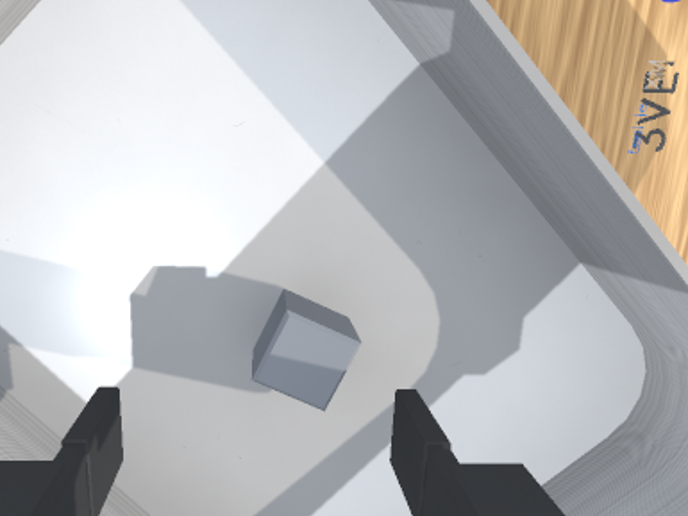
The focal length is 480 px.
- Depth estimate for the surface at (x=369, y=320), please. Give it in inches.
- approx. 6.6 inches
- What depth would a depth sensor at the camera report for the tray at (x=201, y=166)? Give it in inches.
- approx. 5.8 inches
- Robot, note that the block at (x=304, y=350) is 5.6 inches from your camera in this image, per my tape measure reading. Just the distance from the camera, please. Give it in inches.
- 5.6 inches
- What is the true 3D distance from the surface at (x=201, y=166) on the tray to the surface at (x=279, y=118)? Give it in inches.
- approx. 1.1 inches
